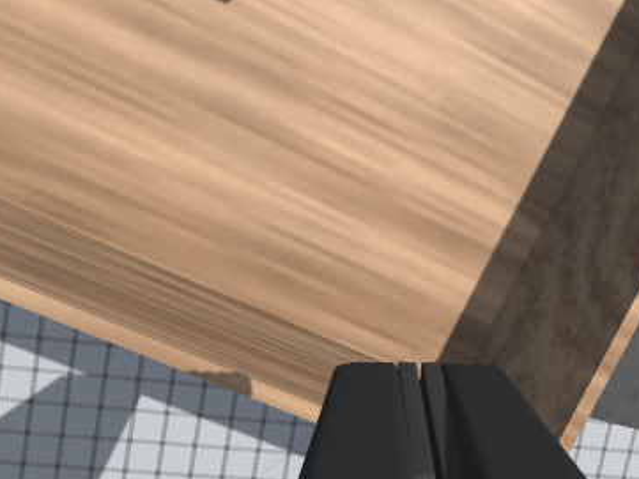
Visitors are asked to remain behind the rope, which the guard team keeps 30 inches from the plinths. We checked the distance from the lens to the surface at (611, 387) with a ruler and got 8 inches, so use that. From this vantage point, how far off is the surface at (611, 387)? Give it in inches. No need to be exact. 8 inches.
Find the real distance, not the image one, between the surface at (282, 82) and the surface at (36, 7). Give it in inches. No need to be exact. ~2 inches.
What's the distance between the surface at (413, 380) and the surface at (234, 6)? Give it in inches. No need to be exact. ~4 inches.
